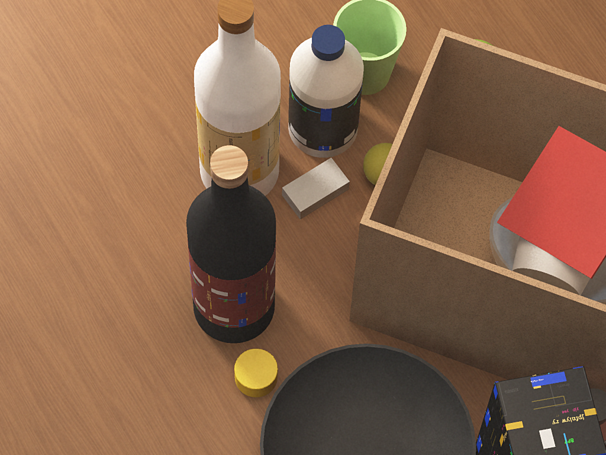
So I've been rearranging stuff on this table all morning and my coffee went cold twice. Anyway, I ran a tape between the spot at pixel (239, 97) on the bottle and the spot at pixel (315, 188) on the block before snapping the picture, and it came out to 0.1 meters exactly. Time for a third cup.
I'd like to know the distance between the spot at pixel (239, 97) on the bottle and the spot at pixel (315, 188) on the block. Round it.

0.1 meters

